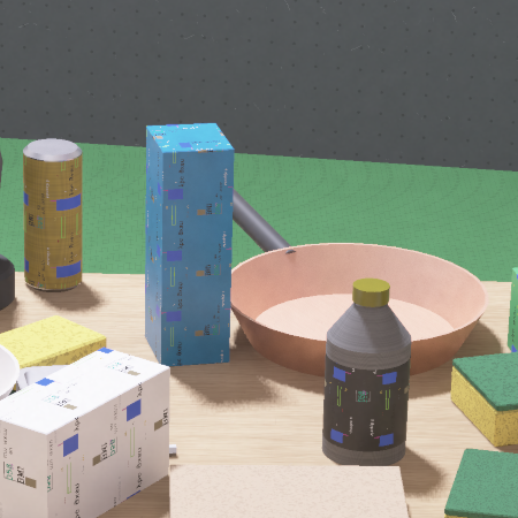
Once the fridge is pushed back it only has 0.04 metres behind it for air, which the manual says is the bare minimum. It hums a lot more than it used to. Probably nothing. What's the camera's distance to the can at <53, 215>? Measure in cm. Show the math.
Actual span: about 14.0 cm
Edge pixels: (52, 139), (52, 291)
Span in pixels = 291 - 139 = 152 px
Focal length: about 2690 px
Distance = focal length * actual span / span in pixels = 2690 * 14.0 / 152 = 247.8 cm
